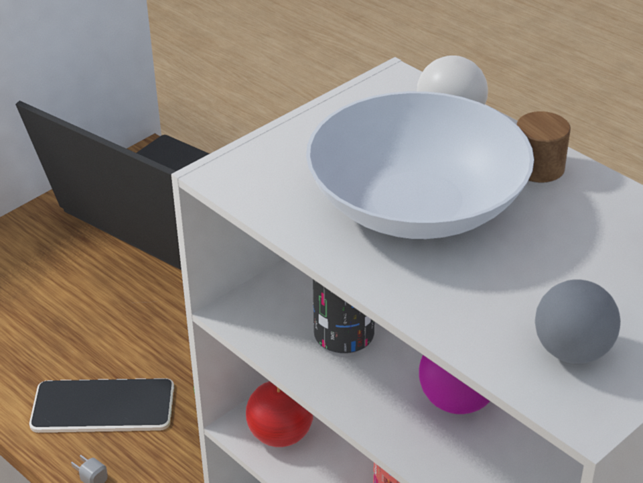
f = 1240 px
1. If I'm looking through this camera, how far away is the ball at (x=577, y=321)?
80.7 centimeters
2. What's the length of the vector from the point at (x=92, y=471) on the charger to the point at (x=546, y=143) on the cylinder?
64.5 centimeters
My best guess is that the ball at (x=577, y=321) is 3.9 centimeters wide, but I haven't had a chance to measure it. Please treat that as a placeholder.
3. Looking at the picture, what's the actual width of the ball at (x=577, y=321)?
5.6 centimeters
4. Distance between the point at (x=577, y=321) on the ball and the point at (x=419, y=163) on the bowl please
25.6 centimeters
